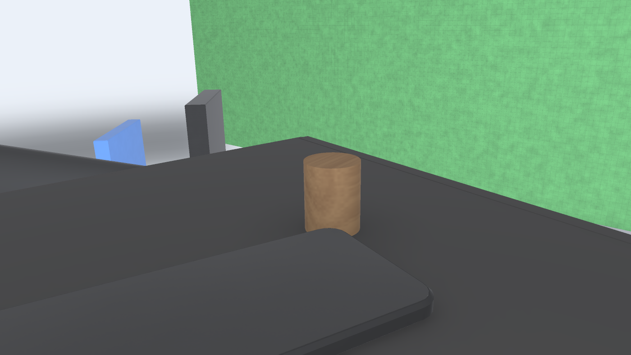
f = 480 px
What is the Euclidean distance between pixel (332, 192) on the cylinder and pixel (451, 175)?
408 centimetres
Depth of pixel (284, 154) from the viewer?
39.1 centimetres
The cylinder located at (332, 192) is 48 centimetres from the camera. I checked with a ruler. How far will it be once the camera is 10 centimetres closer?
38 centimetres
